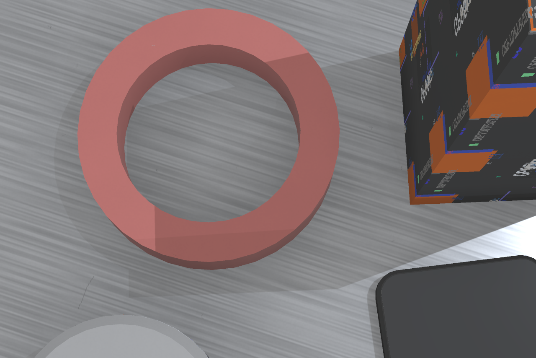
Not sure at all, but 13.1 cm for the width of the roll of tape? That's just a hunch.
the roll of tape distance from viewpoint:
44.1 cm
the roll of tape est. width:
10.8 cm
